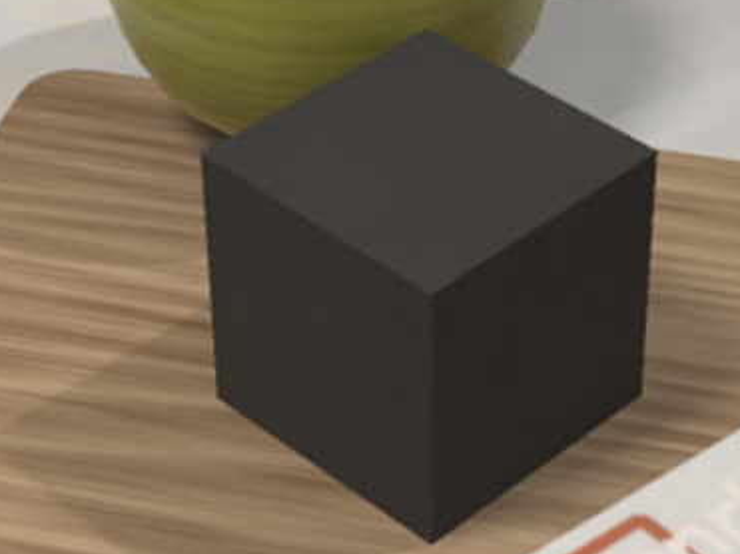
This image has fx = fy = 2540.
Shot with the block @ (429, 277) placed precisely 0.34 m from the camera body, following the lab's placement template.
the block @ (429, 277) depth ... 0.34 m
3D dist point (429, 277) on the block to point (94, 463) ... 0.07 m
